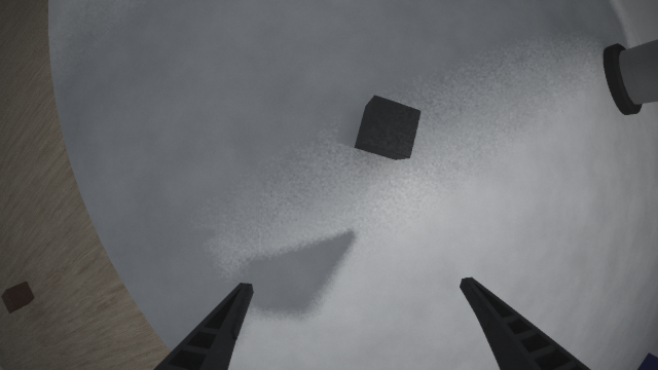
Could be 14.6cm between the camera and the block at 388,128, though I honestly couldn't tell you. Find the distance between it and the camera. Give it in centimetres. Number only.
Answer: 14
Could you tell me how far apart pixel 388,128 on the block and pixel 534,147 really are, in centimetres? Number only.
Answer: 13.9
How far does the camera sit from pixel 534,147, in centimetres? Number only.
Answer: 17.6
